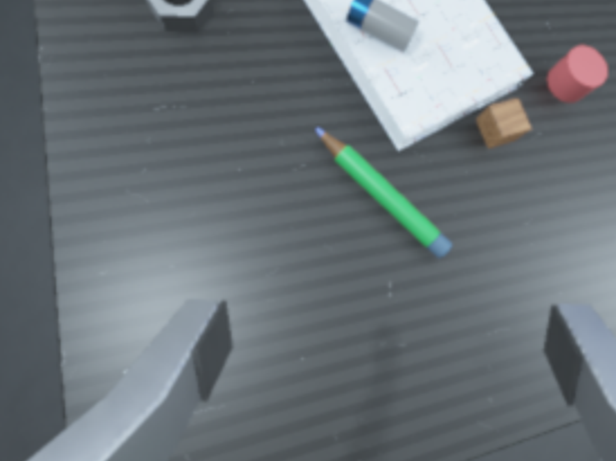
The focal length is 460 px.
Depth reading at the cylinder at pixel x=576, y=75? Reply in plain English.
Relative to the camera, the cylinder at pixel x=576, y=75 sits at a depth of 13.3 inches.

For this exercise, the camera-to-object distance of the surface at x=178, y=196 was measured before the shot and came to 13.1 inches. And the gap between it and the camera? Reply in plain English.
The camera sees the surface at x=178, y=196 at a depth of 13.1 inches.

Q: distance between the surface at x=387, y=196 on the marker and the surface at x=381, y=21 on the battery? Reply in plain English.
The 3D distance between the surface at x=387, y=196 on the marker and the surface at x=381, y=21 on the battery comes to 5 inches.

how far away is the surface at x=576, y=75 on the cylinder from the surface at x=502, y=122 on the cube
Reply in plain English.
The distance from the surface at x=502, y=122 on the cube to the surface at x=576, y=75 on the cylinder is 3.3 inches.

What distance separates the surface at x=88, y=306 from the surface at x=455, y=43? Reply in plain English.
Measured in 3D, the distance from the surface at x=88, y=306 to the surface at x=455, y=43 is 12.4 inches.

